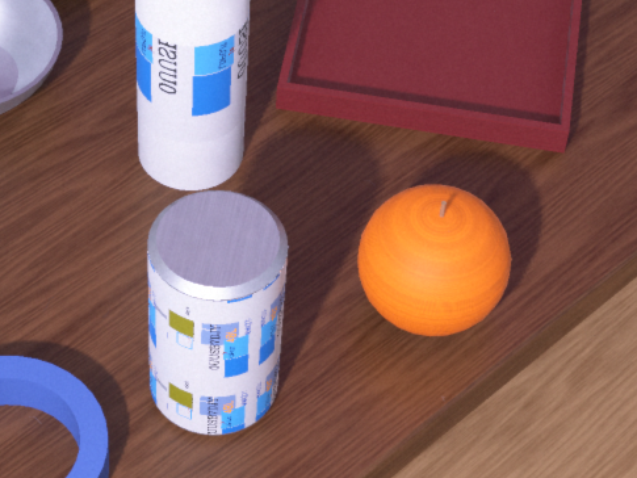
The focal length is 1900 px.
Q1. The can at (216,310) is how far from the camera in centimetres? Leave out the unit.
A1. 87.9

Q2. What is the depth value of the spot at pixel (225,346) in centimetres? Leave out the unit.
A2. 90.2

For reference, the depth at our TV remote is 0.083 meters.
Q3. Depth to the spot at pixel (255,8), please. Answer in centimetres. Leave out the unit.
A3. 116.2

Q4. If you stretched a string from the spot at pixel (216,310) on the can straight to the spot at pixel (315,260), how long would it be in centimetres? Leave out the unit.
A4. 17

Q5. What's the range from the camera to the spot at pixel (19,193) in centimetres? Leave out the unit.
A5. 105.9

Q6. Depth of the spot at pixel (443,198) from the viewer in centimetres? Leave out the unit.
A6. 97.9

